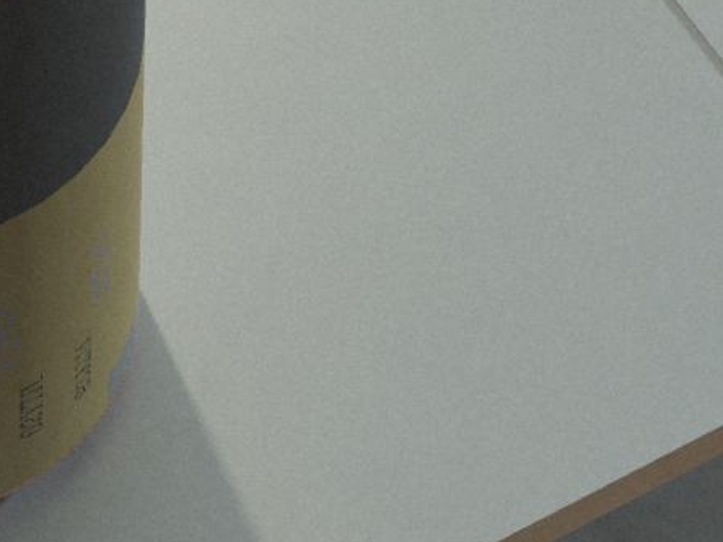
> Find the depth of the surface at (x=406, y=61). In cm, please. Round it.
95cm or so.
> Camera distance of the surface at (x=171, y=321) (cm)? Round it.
The depth is 93cm.
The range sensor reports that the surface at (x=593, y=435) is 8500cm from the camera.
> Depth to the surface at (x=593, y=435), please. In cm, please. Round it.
About 92cm, going by the photo. Is 8500cm a typo?
